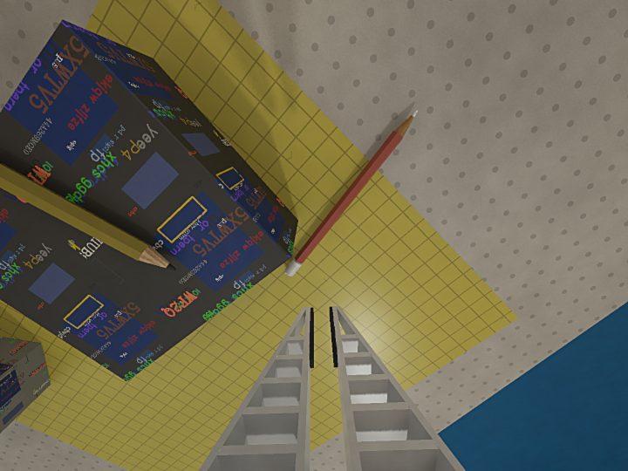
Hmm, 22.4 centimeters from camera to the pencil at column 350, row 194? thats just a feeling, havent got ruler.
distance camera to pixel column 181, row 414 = 28 centimeters.
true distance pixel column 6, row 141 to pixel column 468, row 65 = 24.2 centimeters.
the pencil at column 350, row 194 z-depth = 18 centimeters.
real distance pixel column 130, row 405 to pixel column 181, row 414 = 5.4 centimeters.
